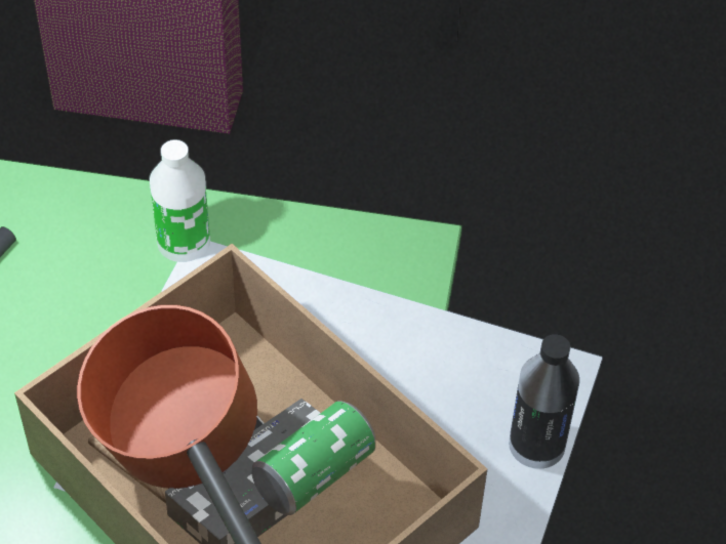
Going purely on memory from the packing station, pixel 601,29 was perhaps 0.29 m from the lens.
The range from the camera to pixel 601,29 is 3.52 m.
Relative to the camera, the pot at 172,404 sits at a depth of 1.77 m.
